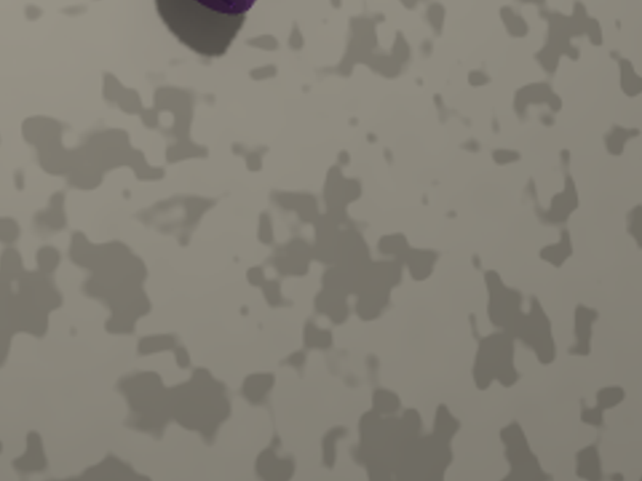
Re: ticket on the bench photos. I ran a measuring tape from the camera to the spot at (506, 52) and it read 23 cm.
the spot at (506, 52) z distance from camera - 23 cm
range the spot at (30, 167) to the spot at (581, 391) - 10.2 cm
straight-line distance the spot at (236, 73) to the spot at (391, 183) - 3.2 cm
